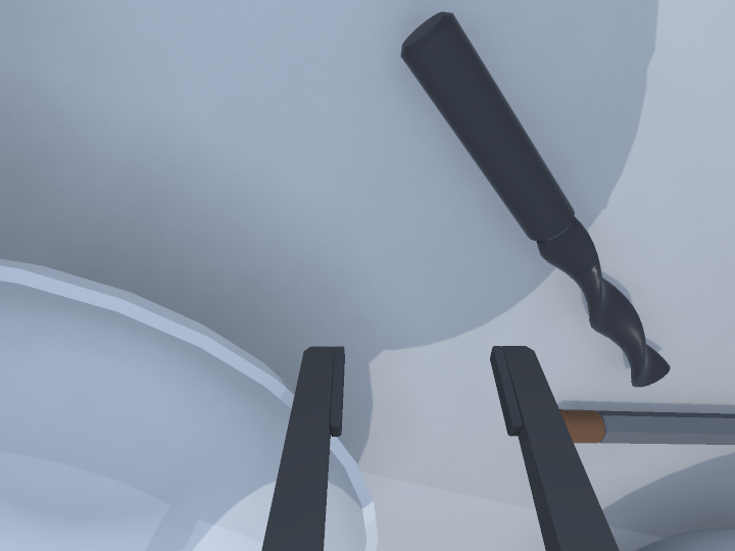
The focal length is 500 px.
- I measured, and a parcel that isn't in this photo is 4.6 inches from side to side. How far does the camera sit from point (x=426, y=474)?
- 7.2 inches
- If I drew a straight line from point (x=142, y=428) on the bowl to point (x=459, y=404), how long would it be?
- 4 inches
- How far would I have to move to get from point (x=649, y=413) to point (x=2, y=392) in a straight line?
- 8 inches
